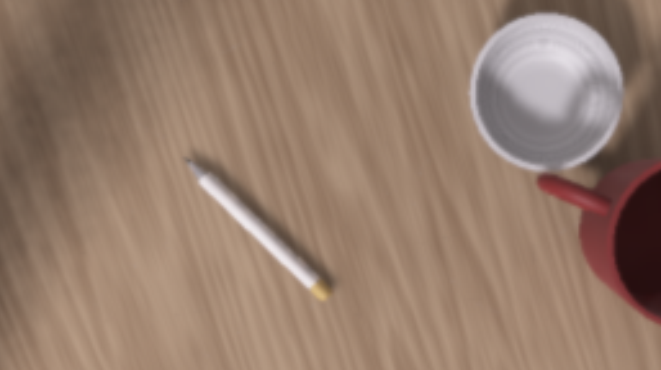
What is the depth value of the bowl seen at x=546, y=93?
roughly 41.8cm
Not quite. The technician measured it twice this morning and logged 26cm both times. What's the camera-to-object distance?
26cm
